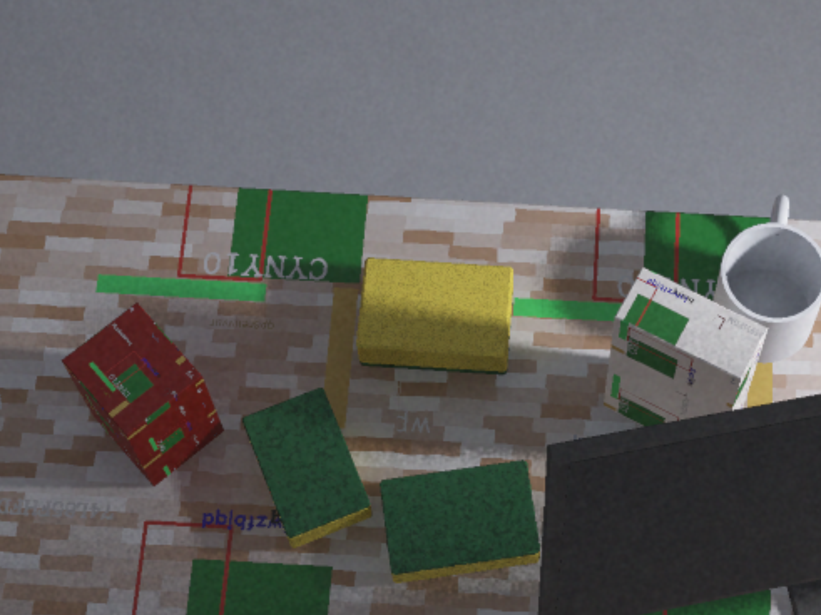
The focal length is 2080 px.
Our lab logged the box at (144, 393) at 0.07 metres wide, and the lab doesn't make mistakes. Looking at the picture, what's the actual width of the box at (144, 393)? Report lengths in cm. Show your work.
True span: about 7.0 cm (your figure)
So the width is 7.0 cm.
